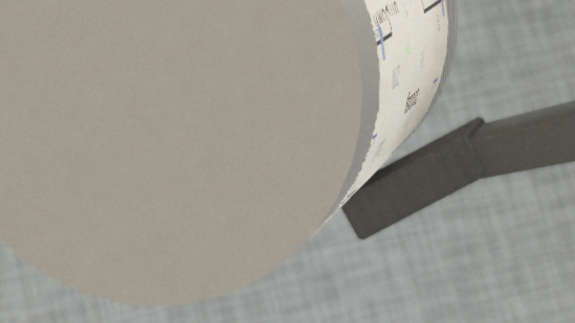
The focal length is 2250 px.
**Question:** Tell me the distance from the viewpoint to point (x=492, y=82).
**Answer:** Seen from the camera, point (x=492, y=82) lies at a depth of 1.273 meters.

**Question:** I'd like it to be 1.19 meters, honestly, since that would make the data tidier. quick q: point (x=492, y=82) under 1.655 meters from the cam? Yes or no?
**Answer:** yes

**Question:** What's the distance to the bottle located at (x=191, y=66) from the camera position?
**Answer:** The camera is separated from the bottle located at (x=191, y=66) by 0.311 meters.

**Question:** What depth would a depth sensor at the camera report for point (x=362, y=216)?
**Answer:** The distance from the camera to point (x=362, y=216) is 0.373 meters.

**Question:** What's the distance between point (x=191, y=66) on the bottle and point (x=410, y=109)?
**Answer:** As the crow flies, point (x=191, y=66) on the bottle to point (x=410, y=109) is 0.058 meters.

